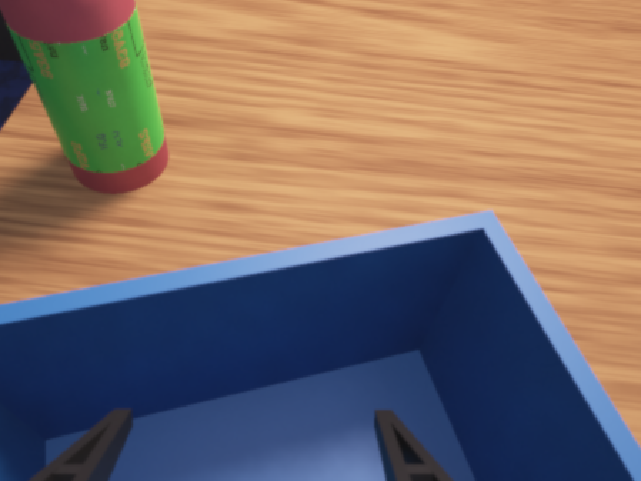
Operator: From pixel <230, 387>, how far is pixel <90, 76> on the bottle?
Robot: about 0.134 m
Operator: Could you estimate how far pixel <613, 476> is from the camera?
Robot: about 0.116 m
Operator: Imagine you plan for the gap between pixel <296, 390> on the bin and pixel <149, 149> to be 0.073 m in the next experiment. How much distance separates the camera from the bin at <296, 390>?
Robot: about 0.199 m
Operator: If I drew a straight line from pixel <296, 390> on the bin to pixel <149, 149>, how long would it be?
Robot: about 0.136 m
